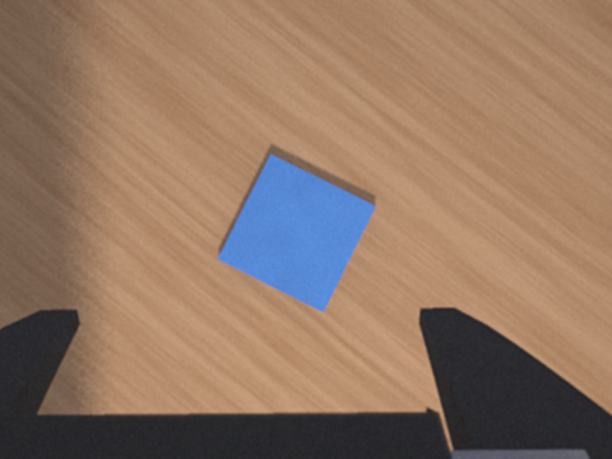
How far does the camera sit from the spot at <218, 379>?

310 mm

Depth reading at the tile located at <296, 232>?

308 mm

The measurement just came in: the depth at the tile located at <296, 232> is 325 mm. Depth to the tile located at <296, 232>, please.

325 mm

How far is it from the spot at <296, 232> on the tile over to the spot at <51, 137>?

157 mm

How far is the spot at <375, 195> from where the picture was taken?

330 mm

